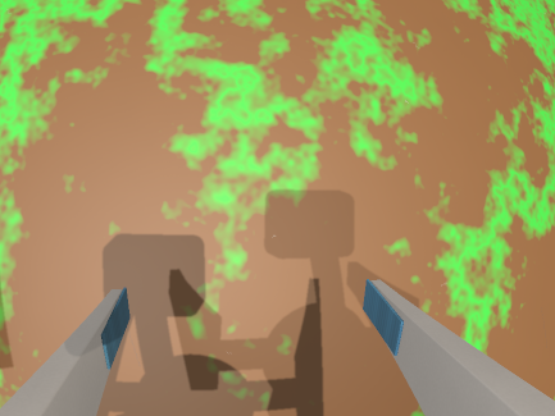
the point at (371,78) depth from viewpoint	9.7 in.
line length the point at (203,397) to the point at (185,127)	6.1 in.
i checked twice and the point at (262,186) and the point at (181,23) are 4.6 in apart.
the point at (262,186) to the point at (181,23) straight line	4.6 in.
